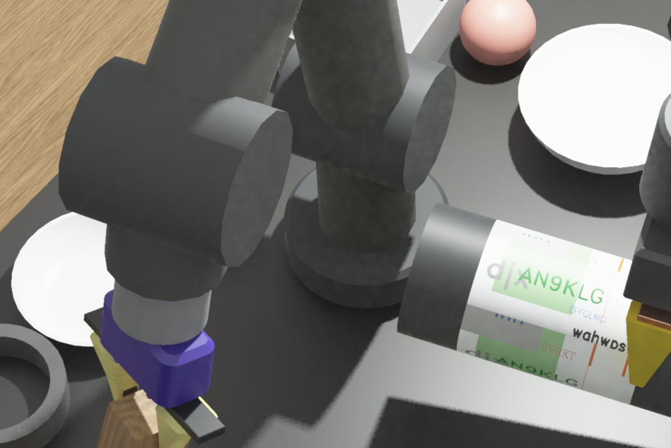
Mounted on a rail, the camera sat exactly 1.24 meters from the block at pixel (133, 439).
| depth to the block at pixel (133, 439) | 1.24 meters |
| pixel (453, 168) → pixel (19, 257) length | 0.26 meters |
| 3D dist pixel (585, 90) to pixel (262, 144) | 0.49 meters |
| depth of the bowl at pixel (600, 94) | 1.59 meters |
